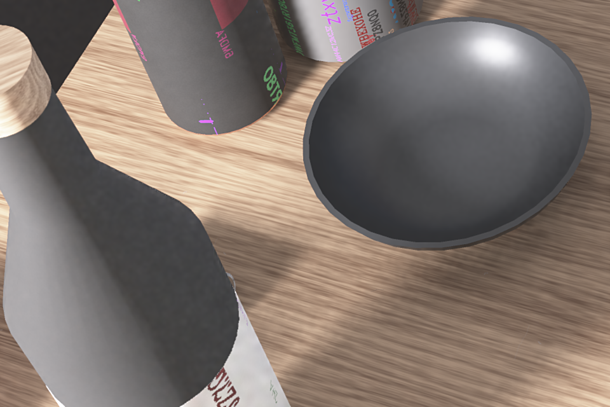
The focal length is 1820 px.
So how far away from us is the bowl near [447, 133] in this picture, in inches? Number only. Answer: 34.1
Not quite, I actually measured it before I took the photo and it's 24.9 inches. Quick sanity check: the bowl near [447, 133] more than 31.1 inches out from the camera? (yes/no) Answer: no
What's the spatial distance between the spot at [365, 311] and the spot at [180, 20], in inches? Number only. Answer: 4.5
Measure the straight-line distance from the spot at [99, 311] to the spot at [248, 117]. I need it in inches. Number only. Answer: 8.9
